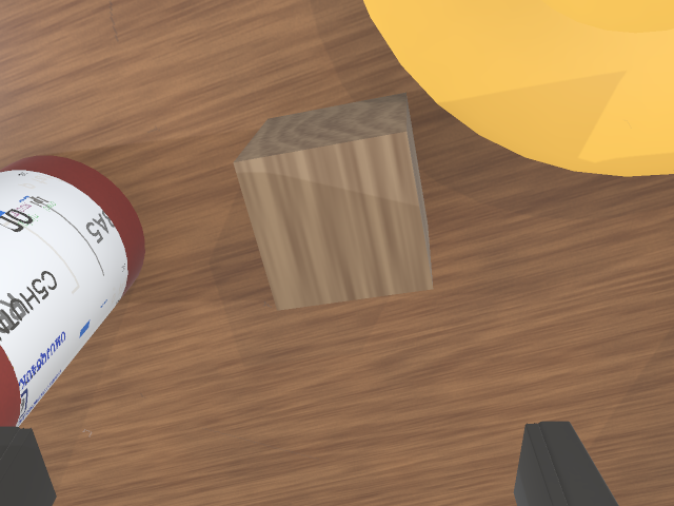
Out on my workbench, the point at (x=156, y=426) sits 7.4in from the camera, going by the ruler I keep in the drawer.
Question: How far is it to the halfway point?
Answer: 3.7in

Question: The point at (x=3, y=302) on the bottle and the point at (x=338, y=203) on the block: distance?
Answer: 2.4in

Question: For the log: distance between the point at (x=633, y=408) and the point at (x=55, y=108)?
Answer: 6.6in

